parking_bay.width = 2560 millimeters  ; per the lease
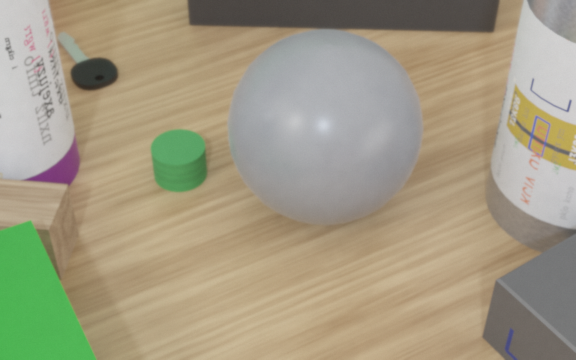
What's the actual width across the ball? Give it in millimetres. Probably around 65 millimeters.
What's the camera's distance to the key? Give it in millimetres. About 401 millimeters.
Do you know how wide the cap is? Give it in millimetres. Probably around 20 millimeters.
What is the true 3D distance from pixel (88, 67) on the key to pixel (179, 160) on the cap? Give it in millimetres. Just about 87 millimeters.
